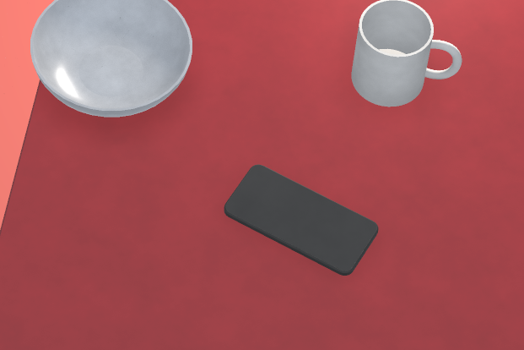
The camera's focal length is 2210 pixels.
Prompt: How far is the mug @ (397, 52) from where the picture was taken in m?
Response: Somewhere near 2.53 metres.

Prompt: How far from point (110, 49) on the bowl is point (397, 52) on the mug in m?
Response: My estimate is 0.33 metres.

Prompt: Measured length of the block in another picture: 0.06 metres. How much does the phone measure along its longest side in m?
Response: Roughly 0.16 metres at its longest.

